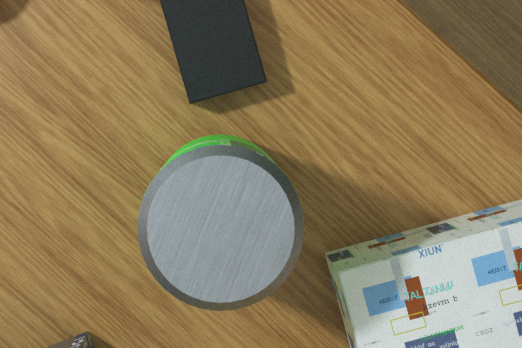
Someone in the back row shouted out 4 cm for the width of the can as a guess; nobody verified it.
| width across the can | 7 cm |
